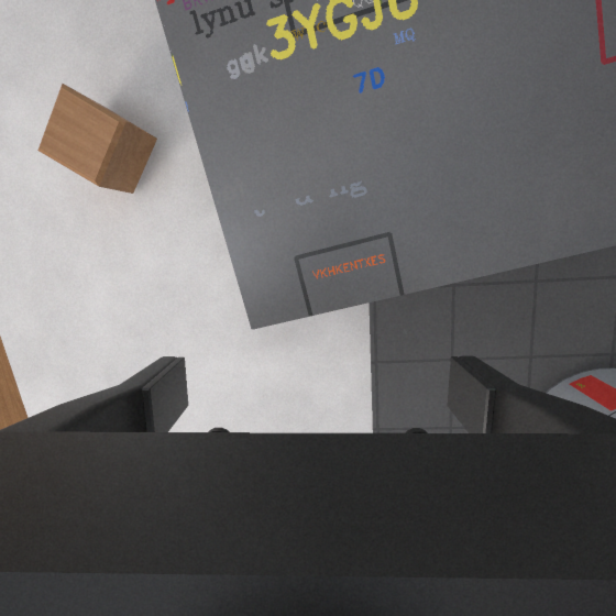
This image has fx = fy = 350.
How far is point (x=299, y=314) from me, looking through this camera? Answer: It's 14.1 centimeters away.
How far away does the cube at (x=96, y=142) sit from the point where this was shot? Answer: Maybe 13 centimeters.
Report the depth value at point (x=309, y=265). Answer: 13.7 centimeters from the camera.
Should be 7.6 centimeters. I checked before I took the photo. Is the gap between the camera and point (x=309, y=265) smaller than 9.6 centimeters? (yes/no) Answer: yes
